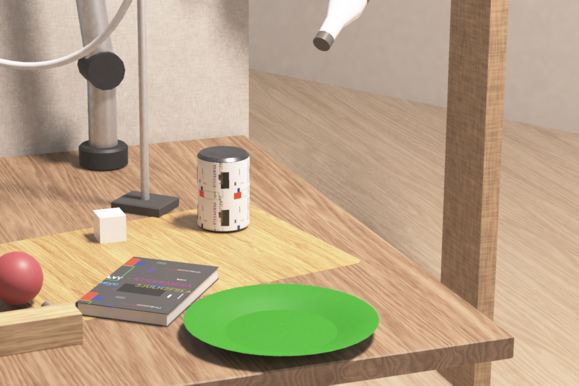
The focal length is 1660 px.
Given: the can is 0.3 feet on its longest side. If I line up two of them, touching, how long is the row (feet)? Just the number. 0.6
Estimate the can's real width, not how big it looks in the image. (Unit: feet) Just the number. 0.2
